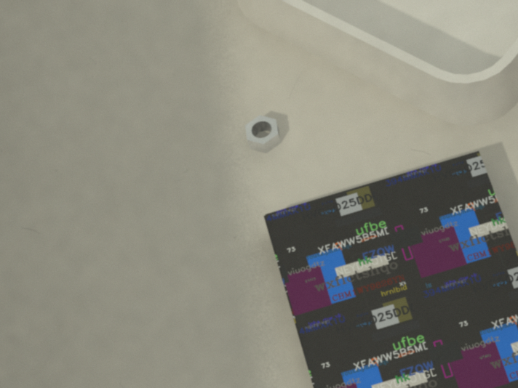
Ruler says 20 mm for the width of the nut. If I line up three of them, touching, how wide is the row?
60 mm
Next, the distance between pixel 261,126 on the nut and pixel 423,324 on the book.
About 185 mm
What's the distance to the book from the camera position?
About 1048 mm
